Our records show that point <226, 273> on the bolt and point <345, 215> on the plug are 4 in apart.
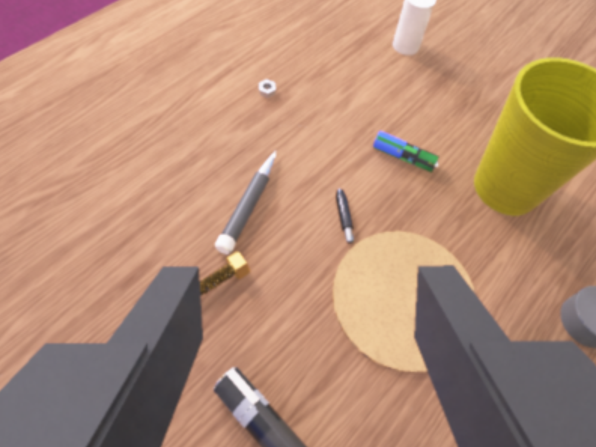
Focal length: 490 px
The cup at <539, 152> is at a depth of 13 in.
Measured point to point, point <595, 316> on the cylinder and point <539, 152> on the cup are 5 in apart.
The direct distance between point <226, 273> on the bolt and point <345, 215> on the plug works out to 4 in.
